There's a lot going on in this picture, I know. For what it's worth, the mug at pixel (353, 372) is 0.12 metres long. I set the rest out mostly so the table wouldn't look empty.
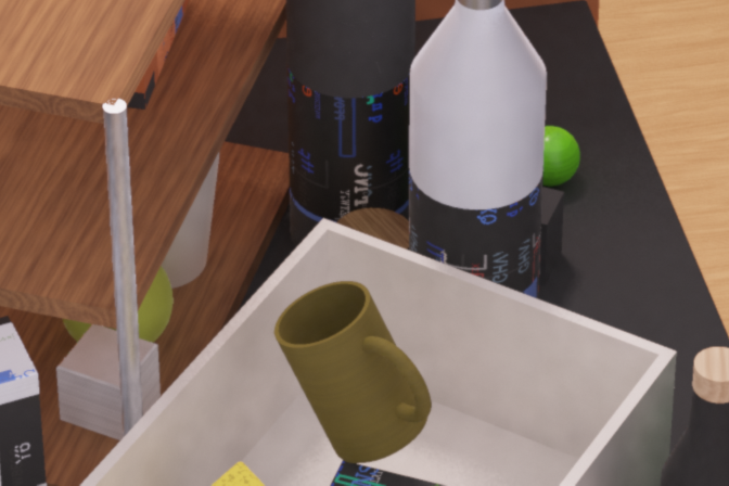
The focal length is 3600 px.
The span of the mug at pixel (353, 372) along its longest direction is 0.12 metres.
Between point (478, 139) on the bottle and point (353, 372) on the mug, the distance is 0.19 metres.
